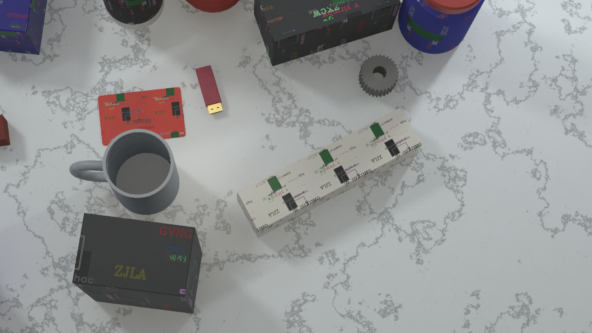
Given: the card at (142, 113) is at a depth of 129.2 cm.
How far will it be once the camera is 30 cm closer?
99.2 cm
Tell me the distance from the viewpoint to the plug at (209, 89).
about 129.1 cm
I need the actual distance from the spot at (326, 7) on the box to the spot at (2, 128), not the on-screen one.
about 38.1 cm
